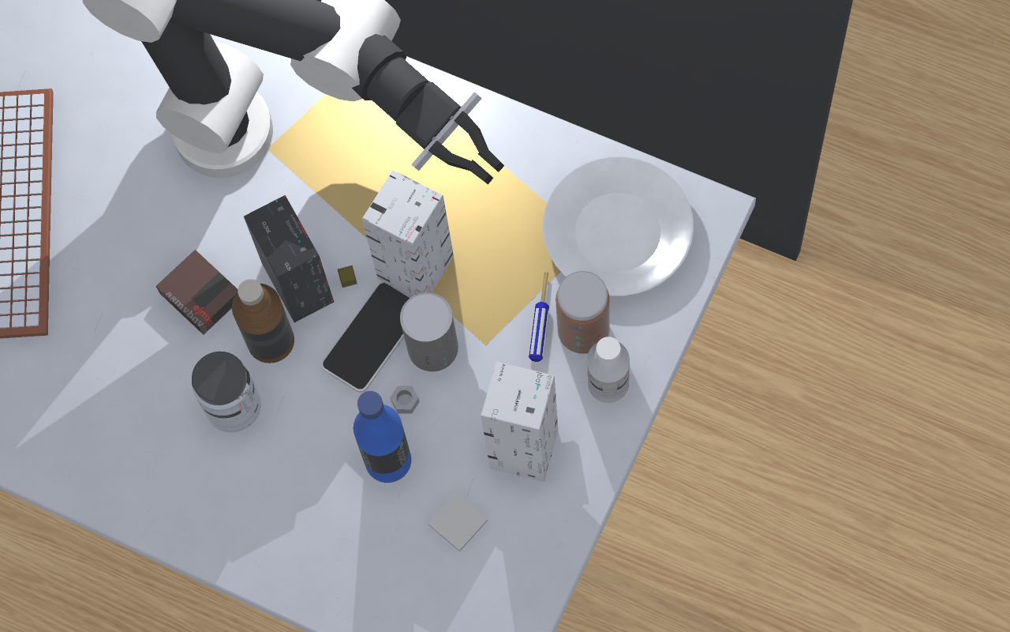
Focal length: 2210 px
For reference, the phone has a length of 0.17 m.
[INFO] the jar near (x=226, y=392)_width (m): 0.09
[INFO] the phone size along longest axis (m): 0.17
